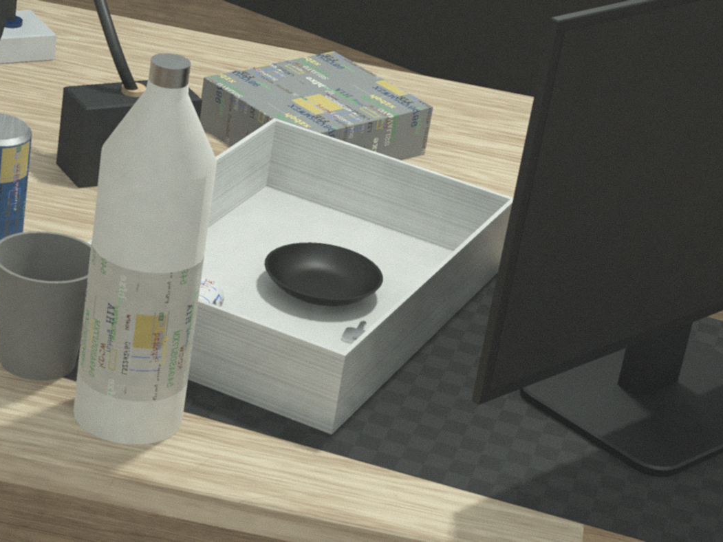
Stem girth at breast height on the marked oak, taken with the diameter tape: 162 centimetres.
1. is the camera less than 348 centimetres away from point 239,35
Nope.
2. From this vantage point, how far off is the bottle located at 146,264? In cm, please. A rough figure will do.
165 centimetres.
